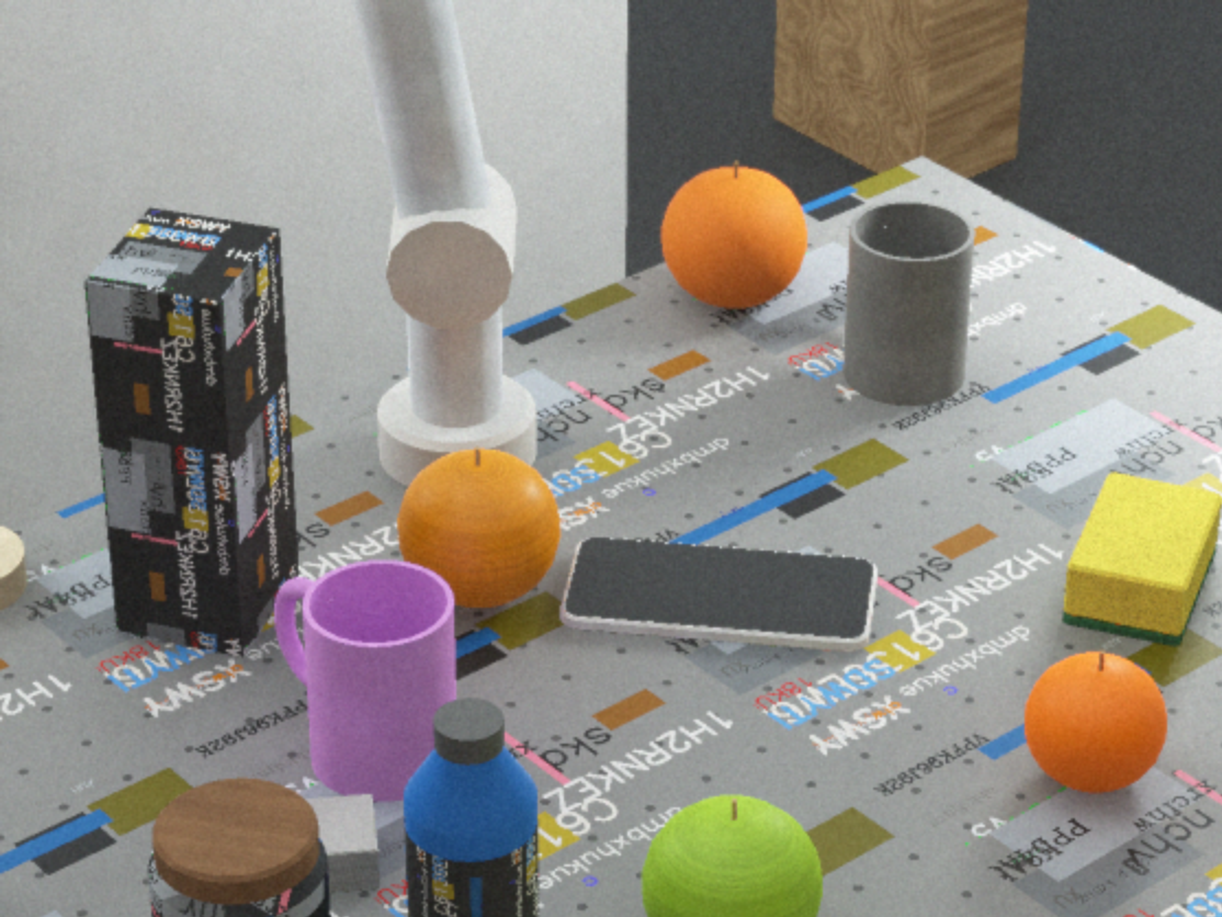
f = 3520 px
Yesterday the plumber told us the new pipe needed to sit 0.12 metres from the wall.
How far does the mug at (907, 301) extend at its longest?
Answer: Looks like 0.11 metres.
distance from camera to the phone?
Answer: That's 1.79 metres.
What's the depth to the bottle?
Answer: Depth: 1.5 metres.
